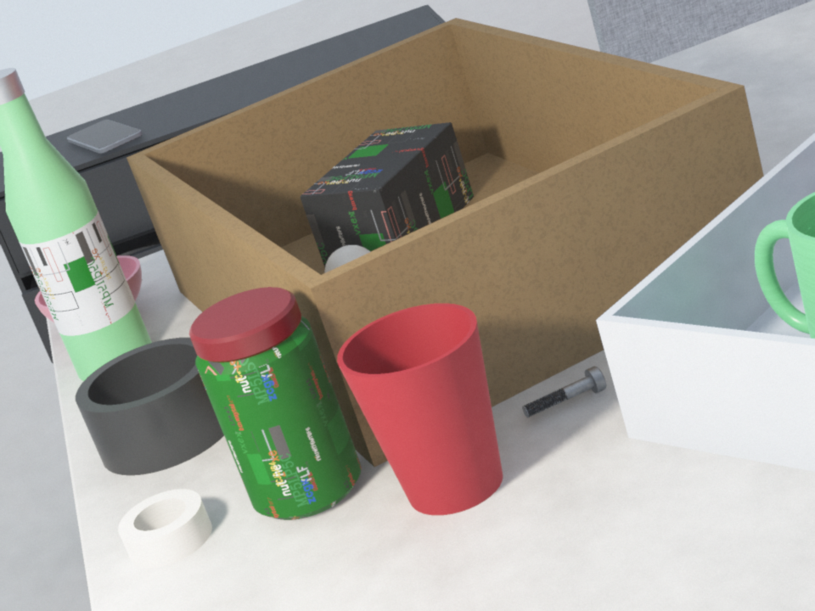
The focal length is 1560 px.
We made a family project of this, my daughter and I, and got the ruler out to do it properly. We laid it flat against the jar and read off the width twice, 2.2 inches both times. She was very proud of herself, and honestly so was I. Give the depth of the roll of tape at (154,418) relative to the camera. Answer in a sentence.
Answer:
The camera is 32.7 inches from the roll of tape at (154,418).
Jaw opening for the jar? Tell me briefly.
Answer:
2.2 inches
